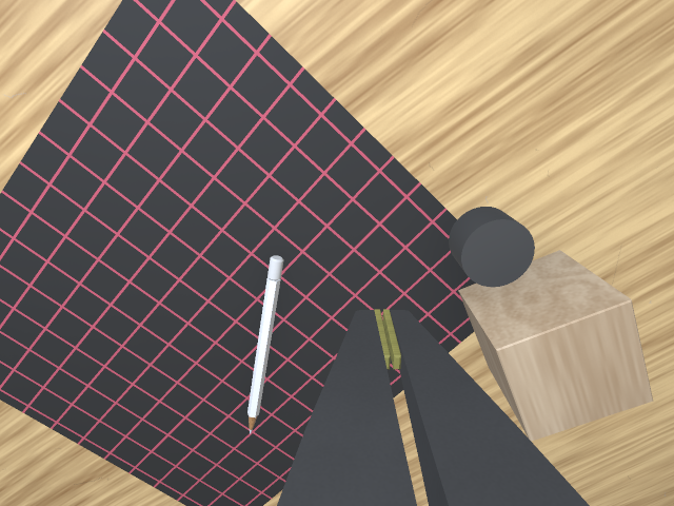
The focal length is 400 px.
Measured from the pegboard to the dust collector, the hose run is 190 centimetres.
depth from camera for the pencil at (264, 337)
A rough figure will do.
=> Around 25 centimetres.
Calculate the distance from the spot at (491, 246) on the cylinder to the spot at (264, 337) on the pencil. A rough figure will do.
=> roughly 14 centimetres
